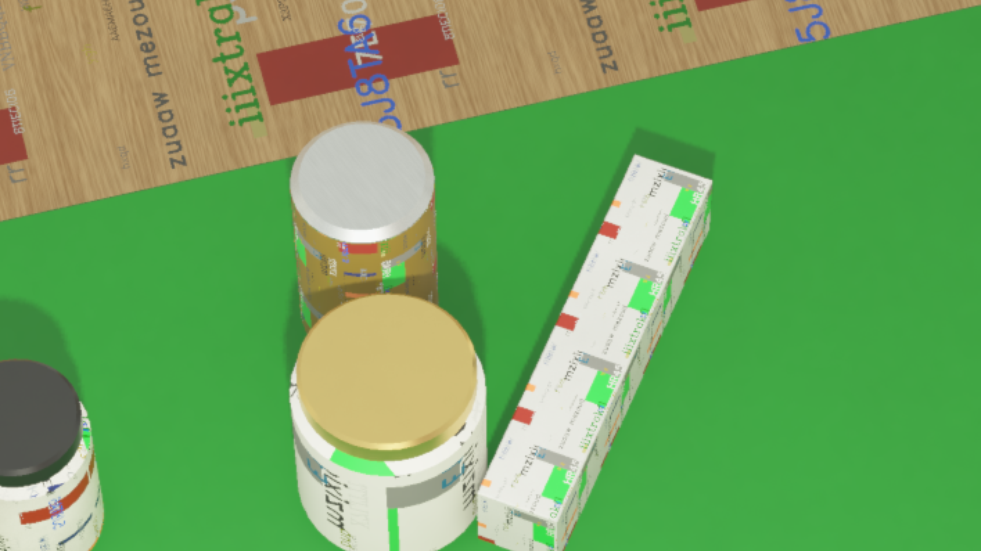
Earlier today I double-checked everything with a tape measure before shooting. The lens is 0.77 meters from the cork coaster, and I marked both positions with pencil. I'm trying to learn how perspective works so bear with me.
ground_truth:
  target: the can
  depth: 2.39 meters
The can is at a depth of 2.39 meters.
